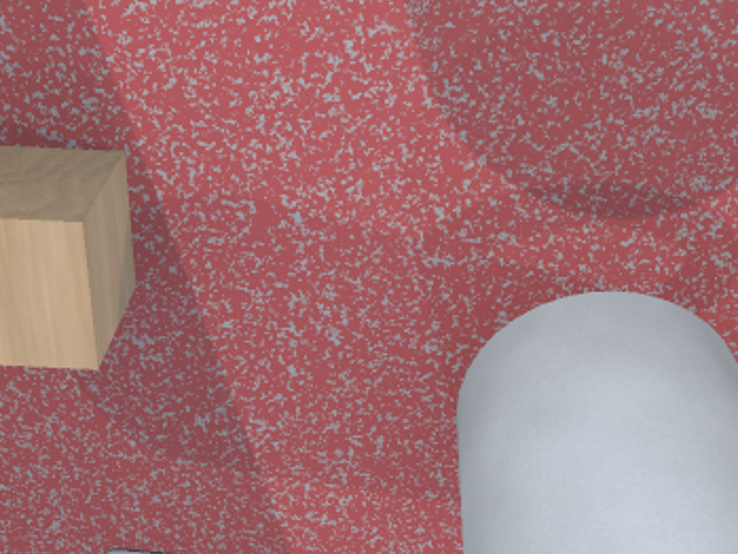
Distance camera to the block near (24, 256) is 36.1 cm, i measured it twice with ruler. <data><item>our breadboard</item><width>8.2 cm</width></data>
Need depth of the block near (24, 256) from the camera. 36.1 cm
